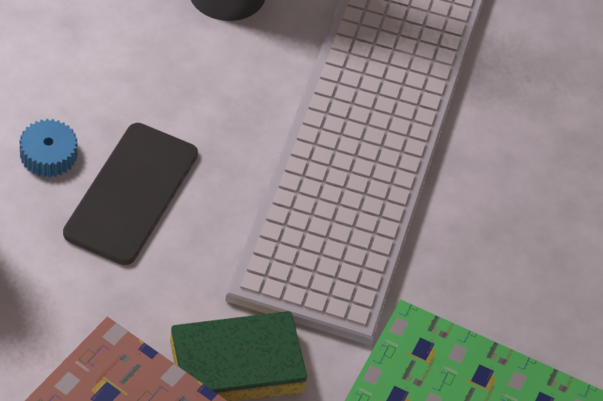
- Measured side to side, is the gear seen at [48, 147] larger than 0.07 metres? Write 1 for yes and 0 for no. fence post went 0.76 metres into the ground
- 0
